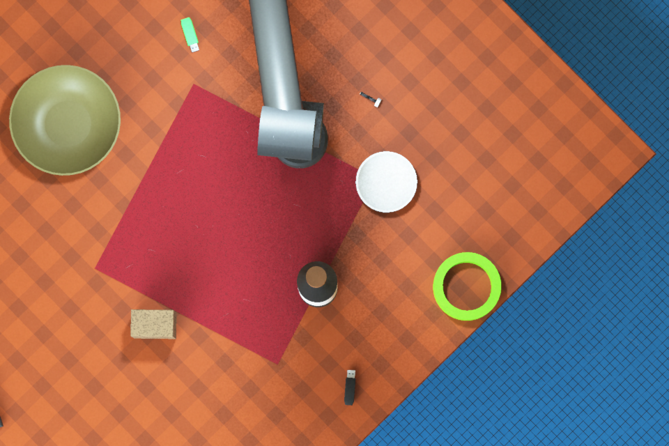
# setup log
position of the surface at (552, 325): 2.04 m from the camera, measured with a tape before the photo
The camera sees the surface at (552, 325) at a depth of 2.04 m.
